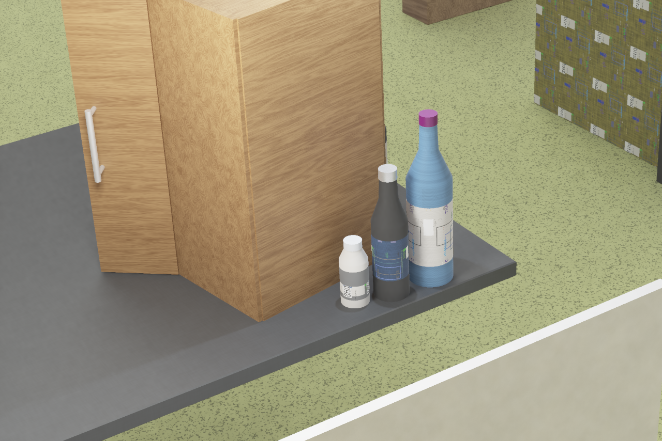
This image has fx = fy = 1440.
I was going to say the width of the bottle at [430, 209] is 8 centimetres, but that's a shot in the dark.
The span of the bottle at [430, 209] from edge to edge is 7 centimetres.
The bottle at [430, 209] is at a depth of 231 centimetres.
